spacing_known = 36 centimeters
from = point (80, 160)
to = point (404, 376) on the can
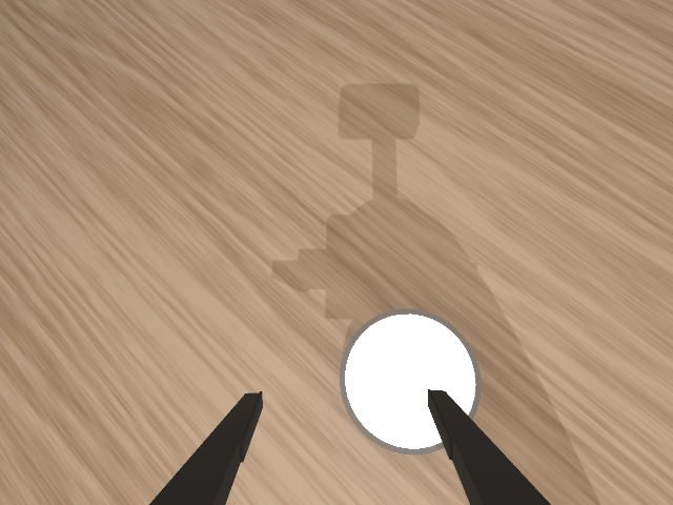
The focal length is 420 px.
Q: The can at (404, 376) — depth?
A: Approx. 27.5 centimeters.
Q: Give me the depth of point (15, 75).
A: Approx. 44 centimeters.
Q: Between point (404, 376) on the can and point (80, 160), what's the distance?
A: 36 centimeters.
